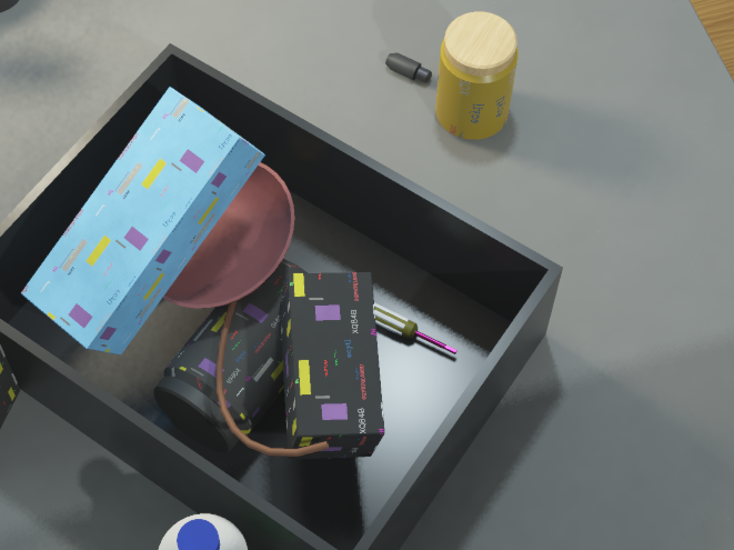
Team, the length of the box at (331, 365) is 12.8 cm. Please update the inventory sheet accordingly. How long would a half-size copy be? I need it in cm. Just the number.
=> 6.4
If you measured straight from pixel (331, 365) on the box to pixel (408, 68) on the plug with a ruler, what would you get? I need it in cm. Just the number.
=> 37
